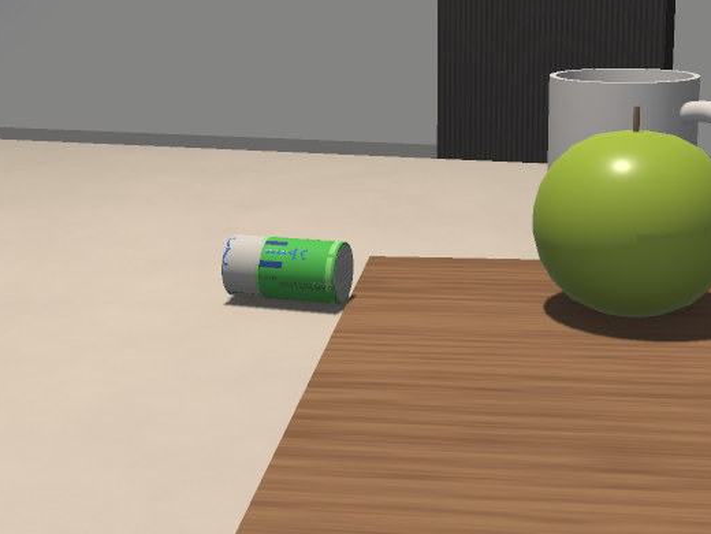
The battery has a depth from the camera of 0.489 m.
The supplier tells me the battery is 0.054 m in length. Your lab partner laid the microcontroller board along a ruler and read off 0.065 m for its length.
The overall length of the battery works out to 0.054 m.
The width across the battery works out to 0.025 m.
